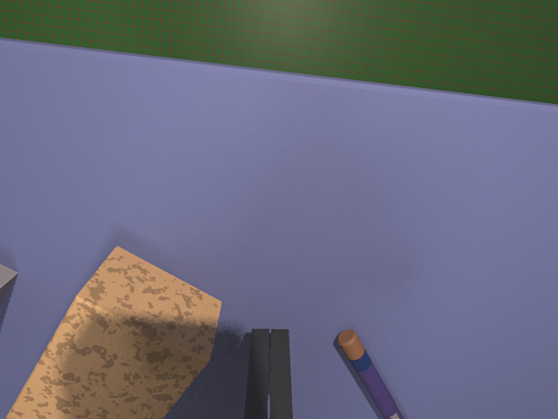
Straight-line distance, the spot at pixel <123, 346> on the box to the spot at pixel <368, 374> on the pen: 11.4 centimeters.
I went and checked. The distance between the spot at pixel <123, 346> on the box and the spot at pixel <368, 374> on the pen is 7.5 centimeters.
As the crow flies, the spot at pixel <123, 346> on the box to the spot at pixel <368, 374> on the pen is 7.5 centimeters.
